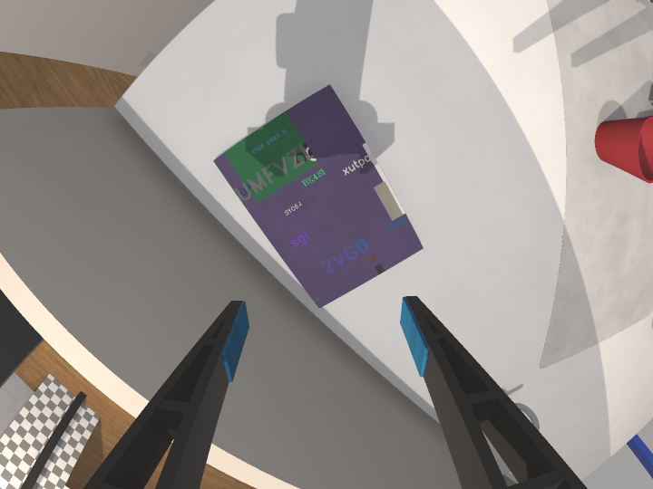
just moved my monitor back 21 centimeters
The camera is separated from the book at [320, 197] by 28 centimeters.
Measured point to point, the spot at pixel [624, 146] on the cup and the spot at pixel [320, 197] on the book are 33.2 centimeters apart.
